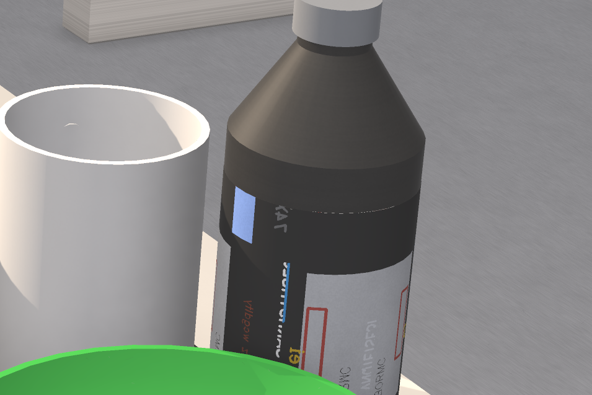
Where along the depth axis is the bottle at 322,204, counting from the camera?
around 939 mm
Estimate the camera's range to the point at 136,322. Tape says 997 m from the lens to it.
That 997 m doesn't fit this picture. I'd estimate 997 mm.
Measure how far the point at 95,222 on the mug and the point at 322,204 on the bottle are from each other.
around 88 mm
